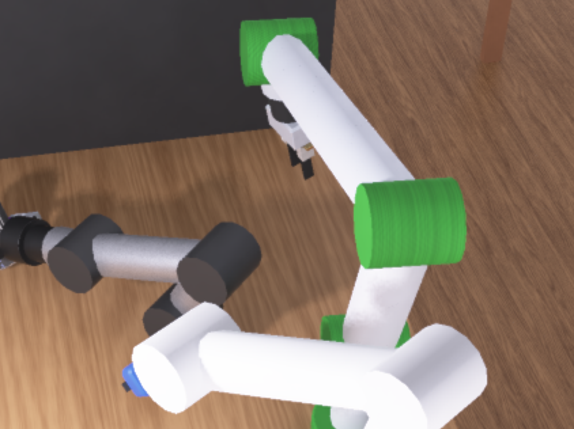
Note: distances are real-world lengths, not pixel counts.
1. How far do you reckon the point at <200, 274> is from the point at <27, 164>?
70 cm
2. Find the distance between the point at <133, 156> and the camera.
246 cm
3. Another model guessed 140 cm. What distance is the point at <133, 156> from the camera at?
246 cm
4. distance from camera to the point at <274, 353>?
139 cm
